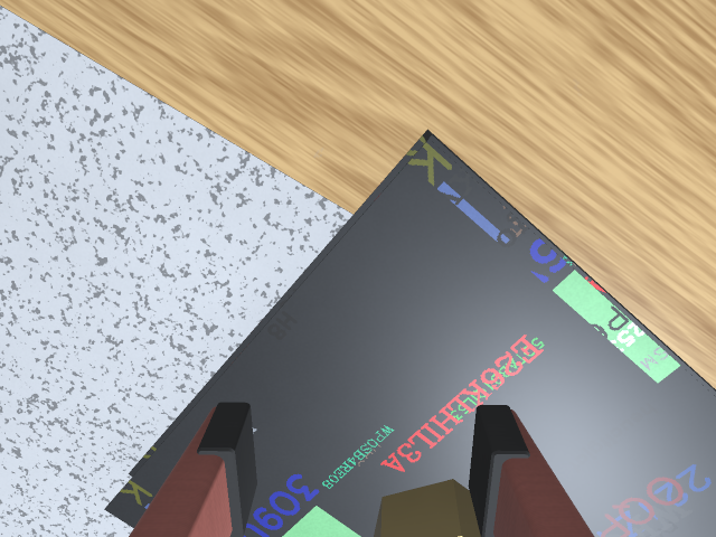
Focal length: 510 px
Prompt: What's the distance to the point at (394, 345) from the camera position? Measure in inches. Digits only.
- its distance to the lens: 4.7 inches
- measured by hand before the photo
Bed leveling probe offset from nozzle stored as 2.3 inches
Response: 4.7

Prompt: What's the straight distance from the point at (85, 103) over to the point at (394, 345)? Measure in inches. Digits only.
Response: 3.6

